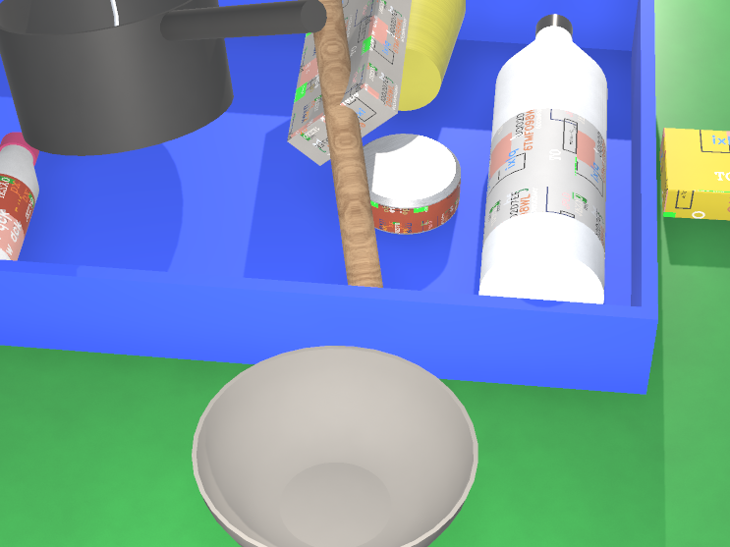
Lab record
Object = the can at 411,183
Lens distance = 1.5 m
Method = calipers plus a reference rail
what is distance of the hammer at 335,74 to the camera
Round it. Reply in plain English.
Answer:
The camera is 1.5 m from the hammer at 335,74.
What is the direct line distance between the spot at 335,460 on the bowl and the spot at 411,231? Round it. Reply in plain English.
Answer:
Straight line: 0.2 m.
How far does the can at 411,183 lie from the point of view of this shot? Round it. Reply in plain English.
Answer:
1.5 m, as you mentioned.
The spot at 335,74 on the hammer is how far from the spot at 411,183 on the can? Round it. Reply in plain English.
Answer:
It comes to 0.1 m.
